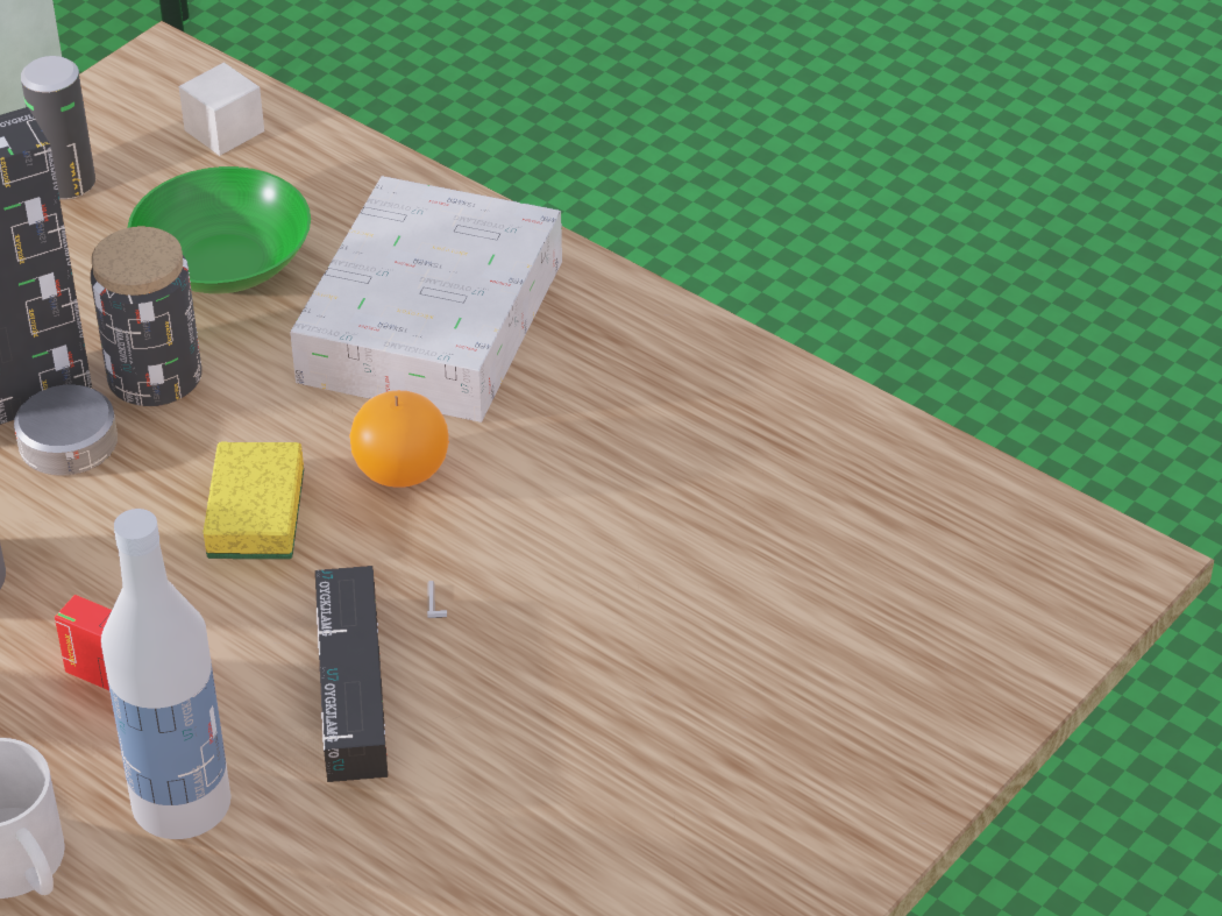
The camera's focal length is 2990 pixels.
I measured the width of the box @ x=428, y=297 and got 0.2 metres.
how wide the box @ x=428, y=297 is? 0.2 metres wide.
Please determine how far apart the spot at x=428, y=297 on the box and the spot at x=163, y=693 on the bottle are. I get 0.6 metres.
